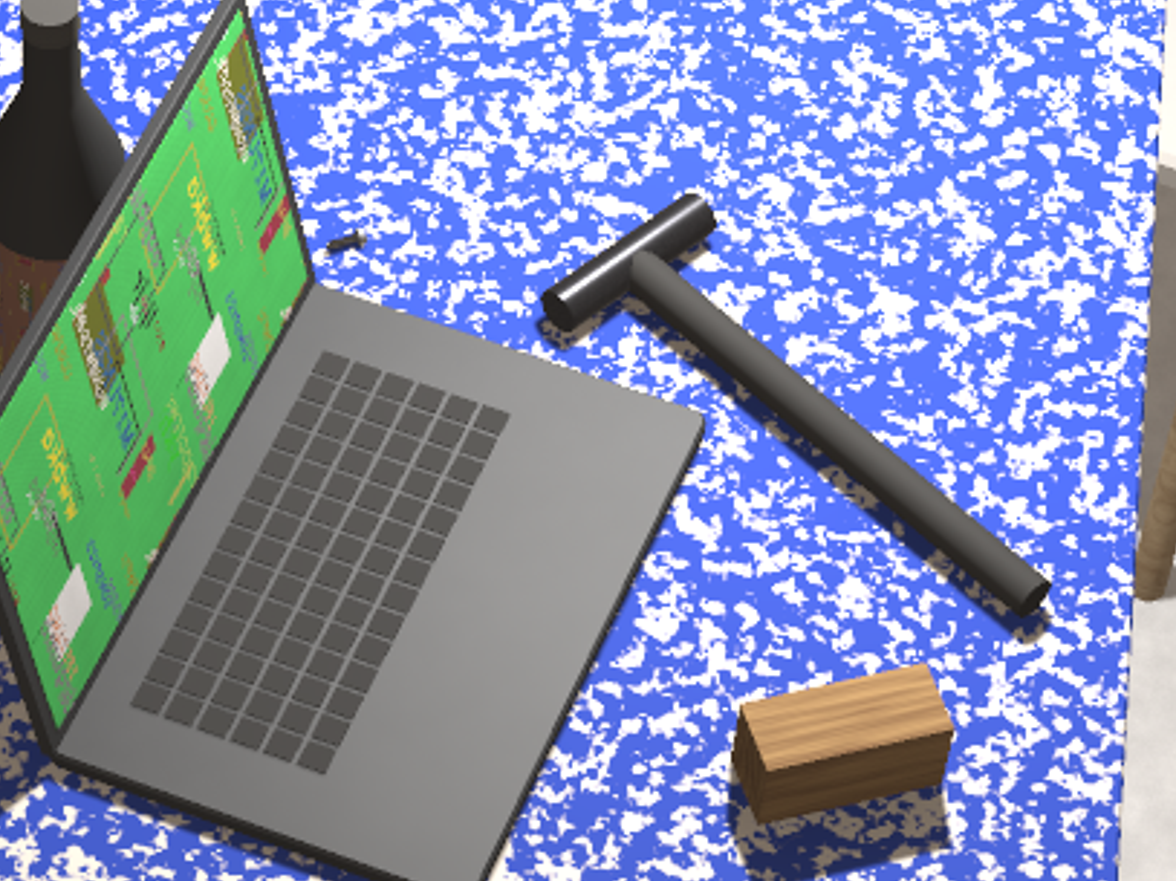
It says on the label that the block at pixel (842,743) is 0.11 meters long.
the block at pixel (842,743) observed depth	2.56 meters.
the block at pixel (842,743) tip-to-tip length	0.11 meters.
